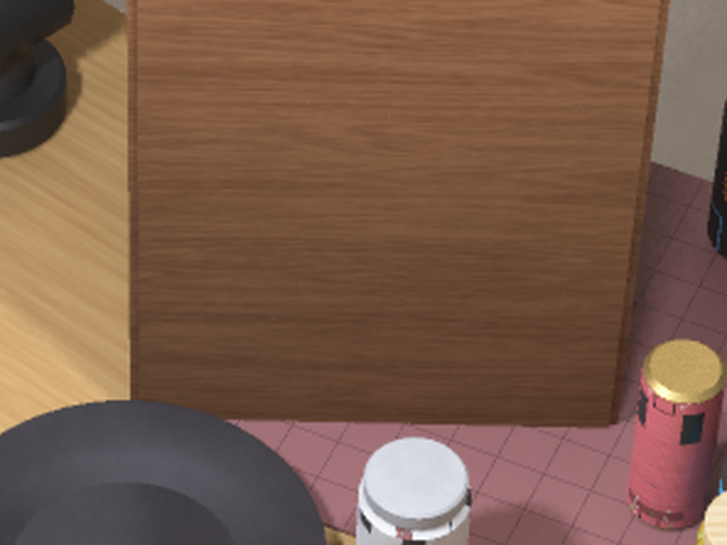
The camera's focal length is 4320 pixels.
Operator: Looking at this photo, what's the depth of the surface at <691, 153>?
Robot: 411 centimetres
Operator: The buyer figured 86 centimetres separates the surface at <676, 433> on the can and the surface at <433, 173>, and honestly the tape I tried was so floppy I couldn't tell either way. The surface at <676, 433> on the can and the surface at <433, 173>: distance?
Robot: 23 centimetres
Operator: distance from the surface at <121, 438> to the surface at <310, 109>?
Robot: 31 centimetres
